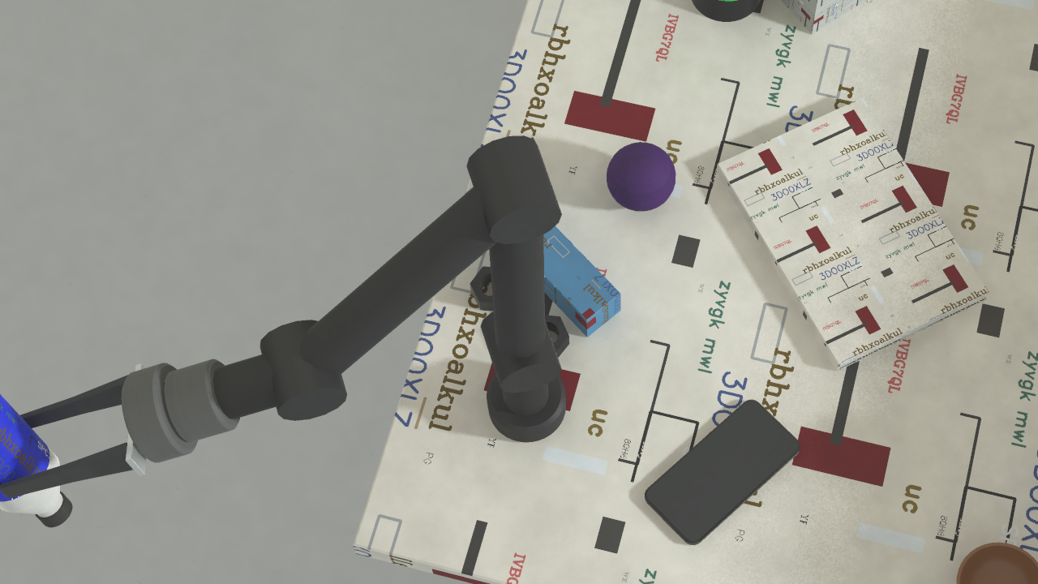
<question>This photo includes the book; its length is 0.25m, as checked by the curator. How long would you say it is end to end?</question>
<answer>0.25m.</answer>
